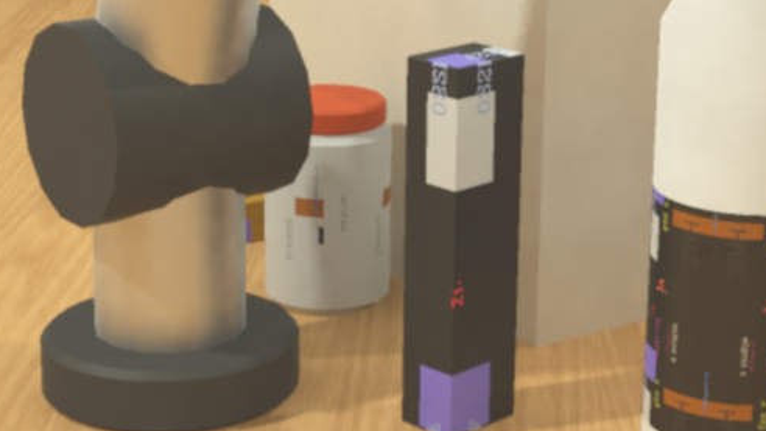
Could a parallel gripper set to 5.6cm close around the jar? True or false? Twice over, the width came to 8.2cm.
False.
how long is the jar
15.4cm.
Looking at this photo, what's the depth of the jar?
That's 127.9cm.
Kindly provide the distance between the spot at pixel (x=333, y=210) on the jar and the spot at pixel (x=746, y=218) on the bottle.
Straight line: 38.7cm.
